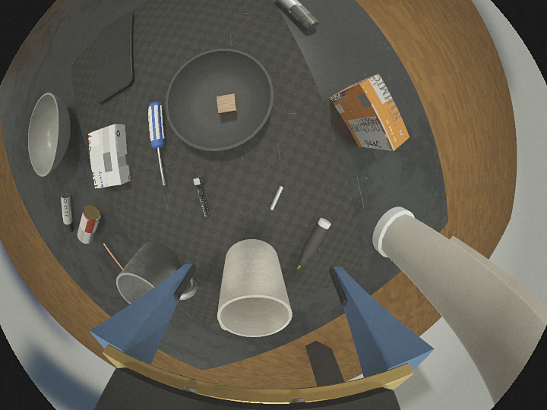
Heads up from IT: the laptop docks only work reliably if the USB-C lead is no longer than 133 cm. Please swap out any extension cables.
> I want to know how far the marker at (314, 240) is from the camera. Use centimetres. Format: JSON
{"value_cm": 24}
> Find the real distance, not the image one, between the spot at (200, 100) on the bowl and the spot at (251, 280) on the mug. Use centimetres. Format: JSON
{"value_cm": 20}
